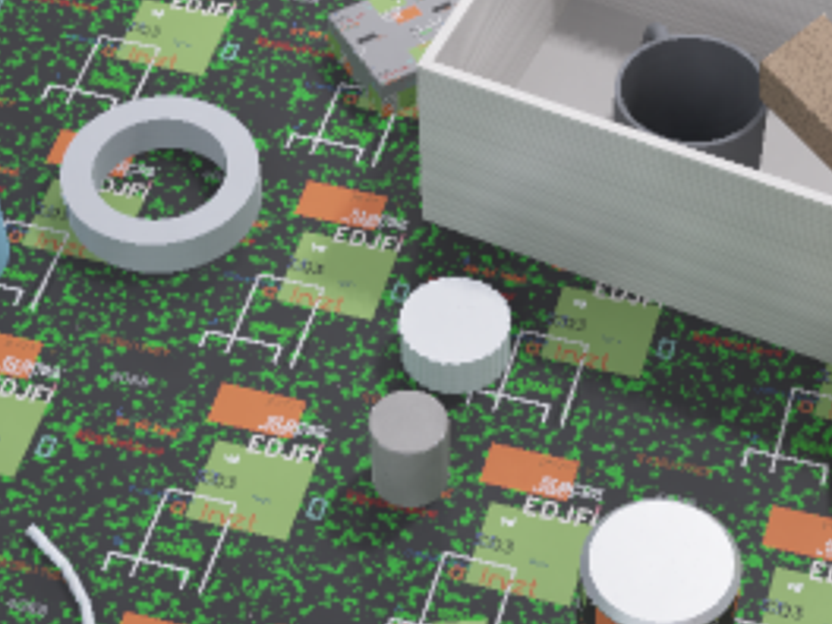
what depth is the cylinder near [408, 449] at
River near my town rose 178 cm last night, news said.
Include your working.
Actual size ~ 4.0 cm
Edges: (370, 449), (449, 449)
Size in the image = 449 - 370 = 79 px
Focal length ~ 2420 px
Depth = focal length * actual size / size in the image = 2420 * 4.0 / 79 = 122.5 cm
